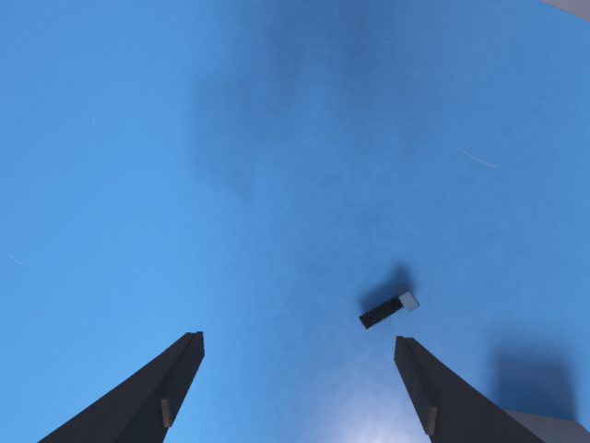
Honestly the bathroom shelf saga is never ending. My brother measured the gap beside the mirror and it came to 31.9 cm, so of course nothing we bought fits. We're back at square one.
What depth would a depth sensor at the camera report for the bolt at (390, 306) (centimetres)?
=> 18.7 cm.
